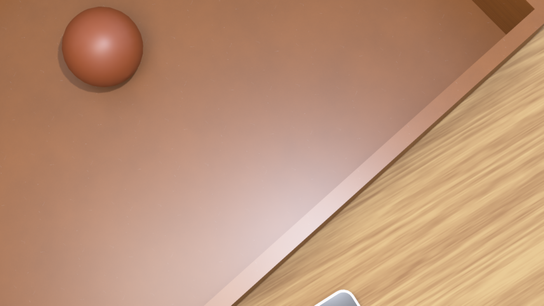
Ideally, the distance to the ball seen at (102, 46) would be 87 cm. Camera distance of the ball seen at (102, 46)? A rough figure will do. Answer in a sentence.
The depth is 68 cm.

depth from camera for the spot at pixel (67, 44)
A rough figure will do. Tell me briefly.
Approximately 69 cm.

